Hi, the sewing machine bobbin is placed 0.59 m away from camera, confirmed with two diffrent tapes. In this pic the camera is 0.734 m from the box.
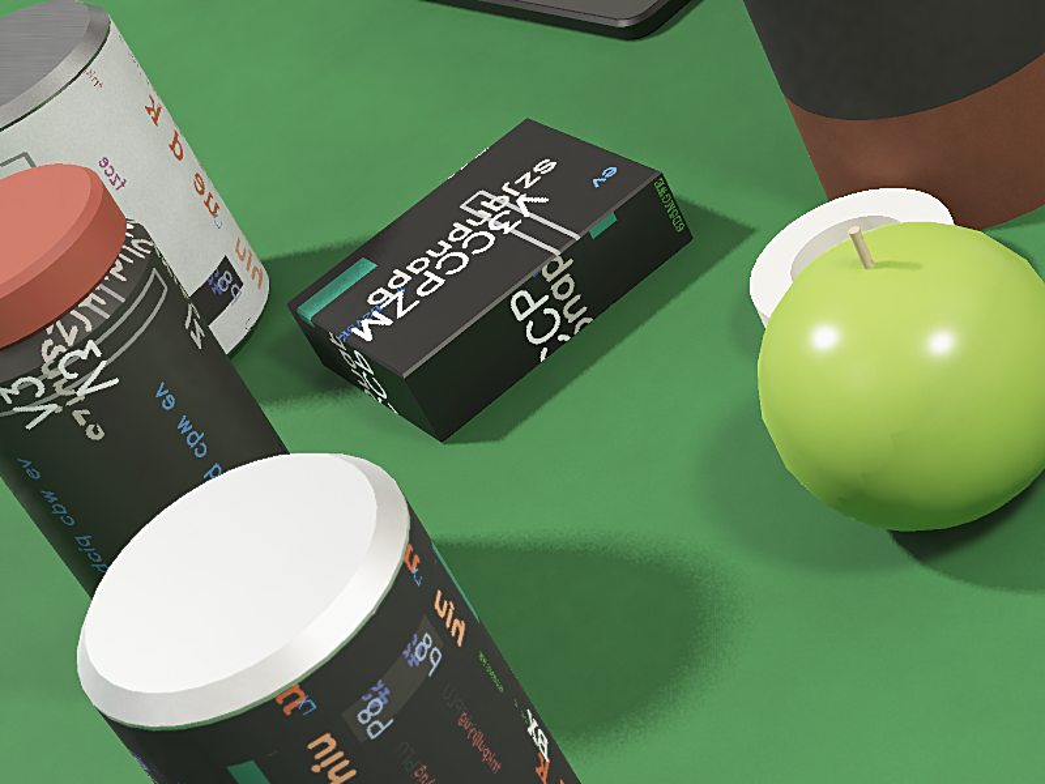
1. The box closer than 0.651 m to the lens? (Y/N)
N
